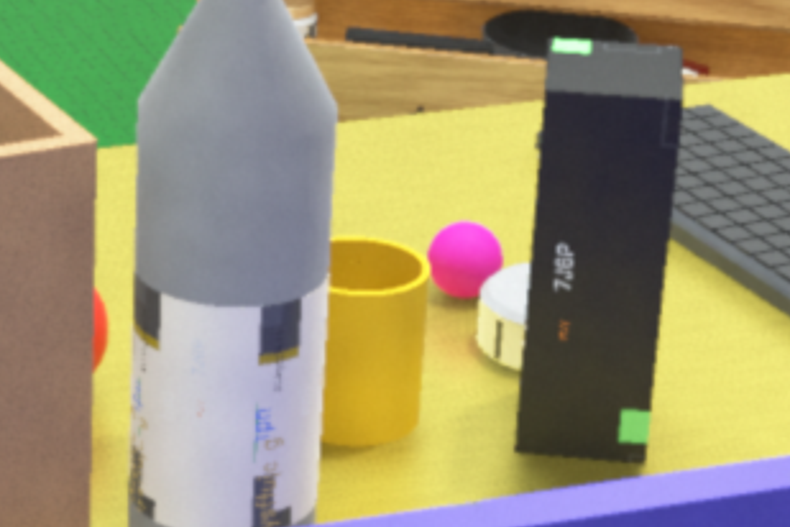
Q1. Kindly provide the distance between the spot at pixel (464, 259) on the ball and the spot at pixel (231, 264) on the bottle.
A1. 1.3 ft

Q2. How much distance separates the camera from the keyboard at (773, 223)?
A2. 5.9 ft

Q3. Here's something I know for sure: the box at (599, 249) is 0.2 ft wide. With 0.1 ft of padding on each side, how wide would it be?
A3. 0.4 ft

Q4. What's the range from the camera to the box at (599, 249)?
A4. 4.7 ft

